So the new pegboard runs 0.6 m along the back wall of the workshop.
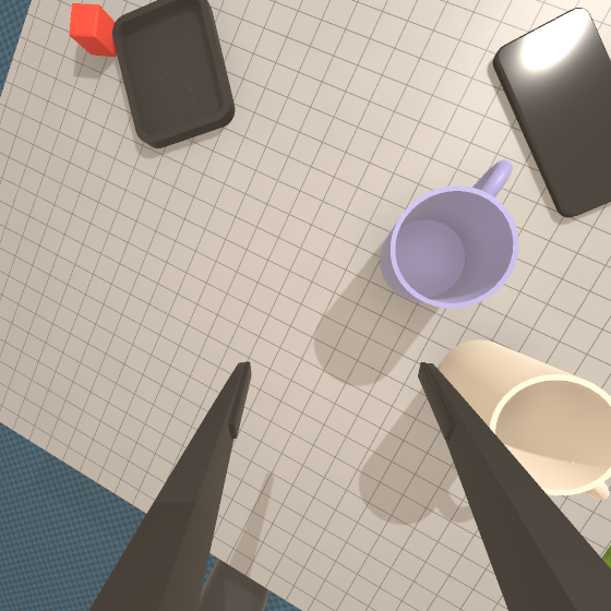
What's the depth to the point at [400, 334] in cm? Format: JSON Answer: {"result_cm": 28.1}
